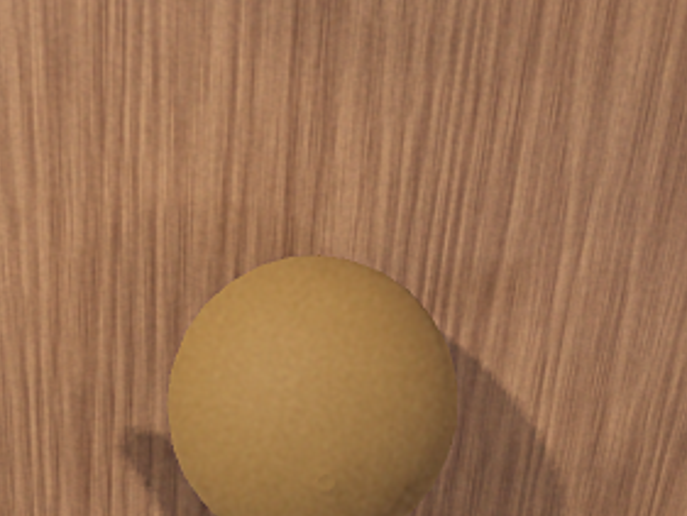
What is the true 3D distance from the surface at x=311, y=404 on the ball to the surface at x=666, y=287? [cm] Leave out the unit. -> 8.1
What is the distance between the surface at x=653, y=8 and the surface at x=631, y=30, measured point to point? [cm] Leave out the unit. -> 0.5
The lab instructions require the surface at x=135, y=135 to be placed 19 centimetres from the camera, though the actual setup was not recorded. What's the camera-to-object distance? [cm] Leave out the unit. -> 10.9
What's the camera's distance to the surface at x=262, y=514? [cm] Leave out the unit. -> 8.4
